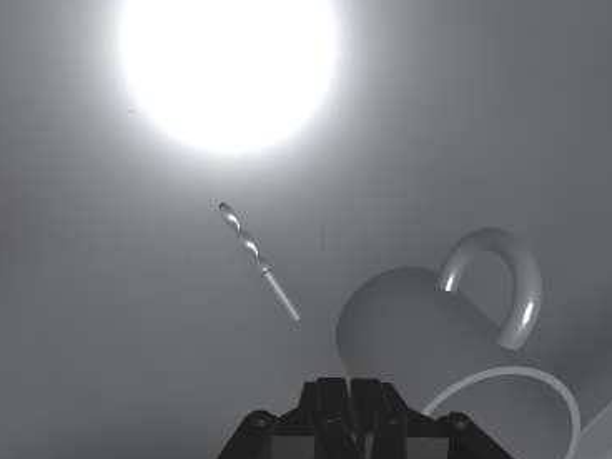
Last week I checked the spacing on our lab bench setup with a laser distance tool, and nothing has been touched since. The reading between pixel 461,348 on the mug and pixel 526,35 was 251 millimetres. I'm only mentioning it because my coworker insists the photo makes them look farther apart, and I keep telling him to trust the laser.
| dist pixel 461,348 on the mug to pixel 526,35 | 251 millimetres |
